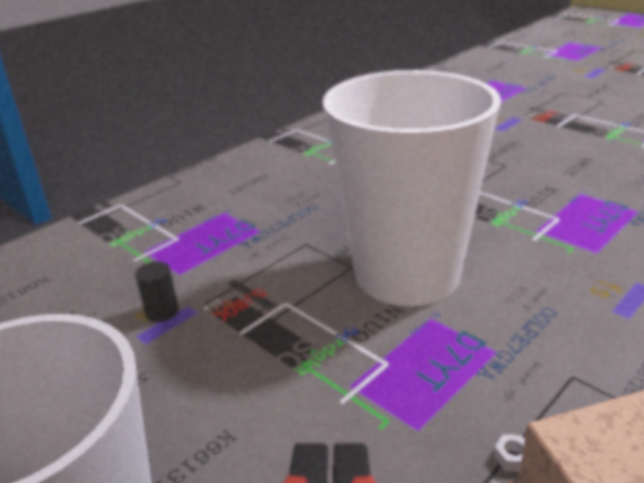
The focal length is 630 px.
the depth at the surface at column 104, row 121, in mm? 2627
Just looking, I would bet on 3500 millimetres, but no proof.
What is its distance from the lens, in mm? 2627
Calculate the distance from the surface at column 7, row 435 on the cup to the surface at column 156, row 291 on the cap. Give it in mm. 141
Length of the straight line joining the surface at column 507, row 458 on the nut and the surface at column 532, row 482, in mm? 61
